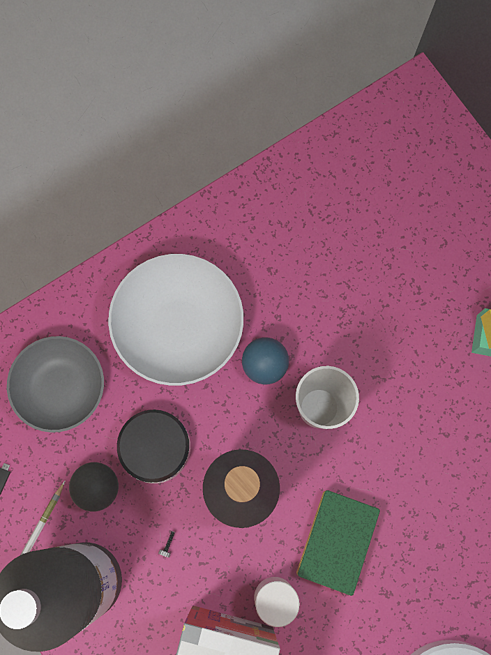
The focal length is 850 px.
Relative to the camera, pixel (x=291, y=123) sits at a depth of 190.2 cm.
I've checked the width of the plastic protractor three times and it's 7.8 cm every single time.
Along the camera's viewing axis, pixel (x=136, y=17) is 195.4 cm out.
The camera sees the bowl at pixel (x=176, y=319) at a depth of 105.8 cm.
